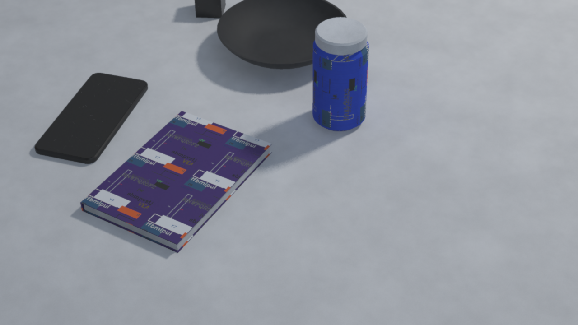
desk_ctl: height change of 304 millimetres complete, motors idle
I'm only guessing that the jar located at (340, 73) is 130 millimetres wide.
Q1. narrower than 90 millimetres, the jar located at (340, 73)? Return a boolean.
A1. True

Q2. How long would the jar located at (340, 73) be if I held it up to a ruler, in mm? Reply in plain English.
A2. around 129 millimetres

